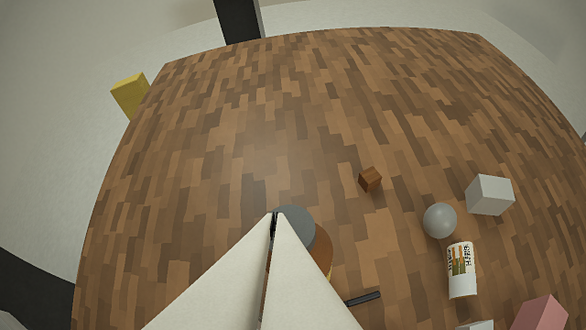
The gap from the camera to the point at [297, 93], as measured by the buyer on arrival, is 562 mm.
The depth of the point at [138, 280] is 320 mm.
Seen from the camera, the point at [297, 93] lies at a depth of 562 mm.
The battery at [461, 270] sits 240 mm from the camera.
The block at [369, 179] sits 360 mm from the camera.
